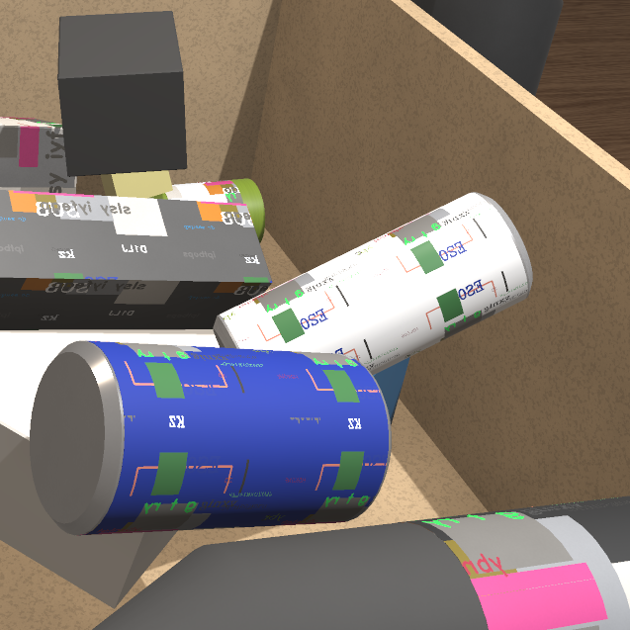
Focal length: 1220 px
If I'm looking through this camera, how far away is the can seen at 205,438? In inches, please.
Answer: 16.2 inches
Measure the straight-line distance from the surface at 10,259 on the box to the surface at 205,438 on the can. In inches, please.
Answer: 5.4 inches
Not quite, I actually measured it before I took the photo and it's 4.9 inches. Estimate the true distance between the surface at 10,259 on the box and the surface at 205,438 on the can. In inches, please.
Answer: 4.9 inches
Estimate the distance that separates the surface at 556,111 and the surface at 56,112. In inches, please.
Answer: 95.6 inches
